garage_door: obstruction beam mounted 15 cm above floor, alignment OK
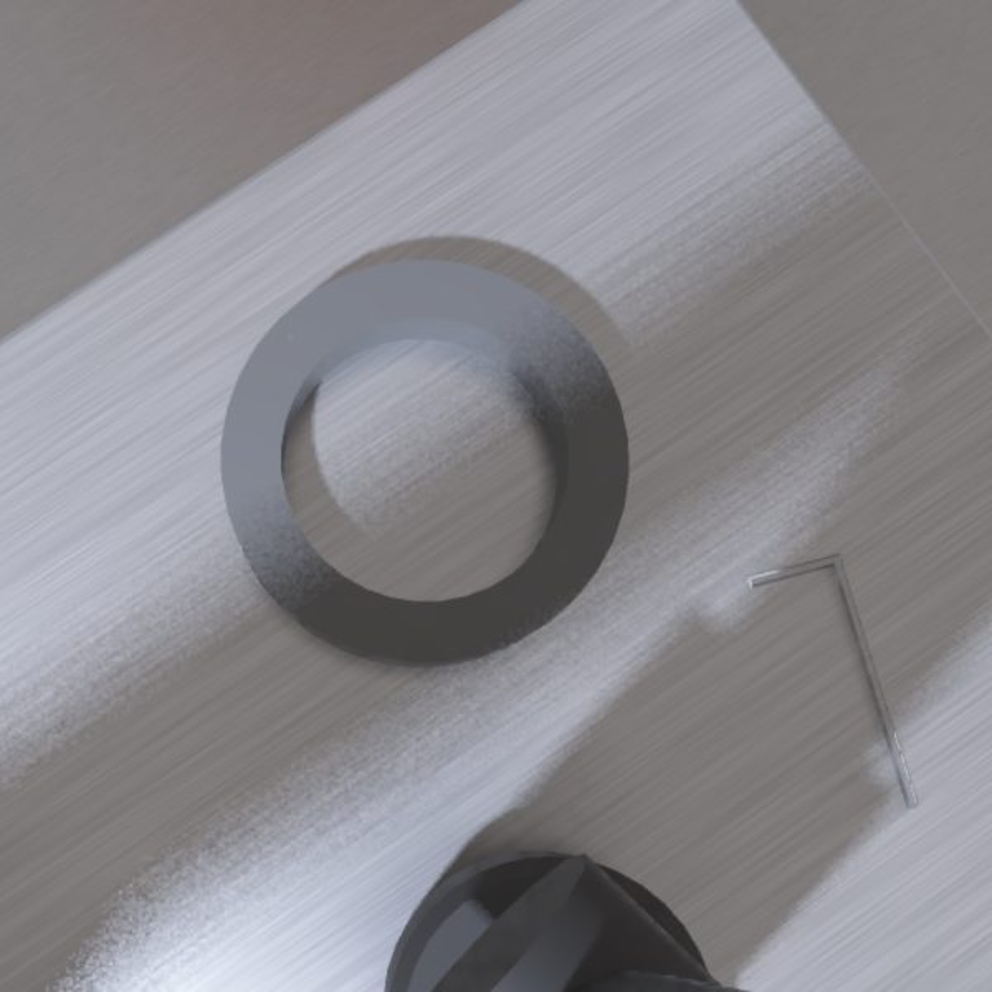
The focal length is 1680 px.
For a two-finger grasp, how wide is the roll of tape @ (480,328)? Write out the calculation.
Depth ≈ 44.3 cm
Opposite edges: (250, 566), (597, 357)
Apparent size = sqrt((597 - 250)^2 + (566 - 357)^2) = 405 px
True size = depth * apparent size / focal length = 44.3 * 405 / 1680 = 10.7 cm
